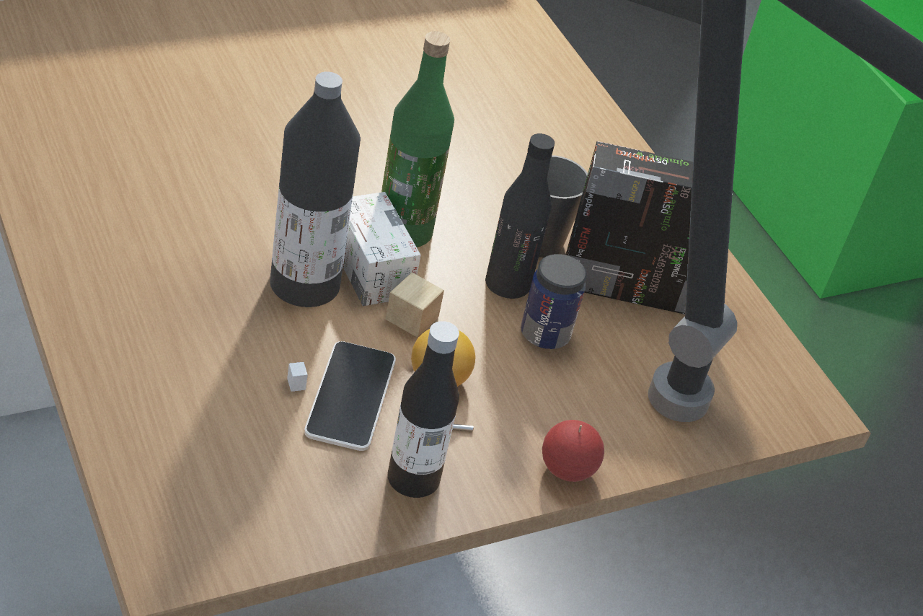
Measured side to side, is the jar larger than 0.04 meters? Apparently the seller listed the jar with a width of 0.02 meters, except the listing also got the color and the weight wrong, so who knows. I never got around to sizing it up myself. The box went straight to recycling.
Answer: Yep
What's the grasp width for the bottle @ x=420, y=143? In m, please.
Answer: 0.07 meters
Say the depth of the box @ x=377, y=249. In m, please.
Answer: 1.86 meters
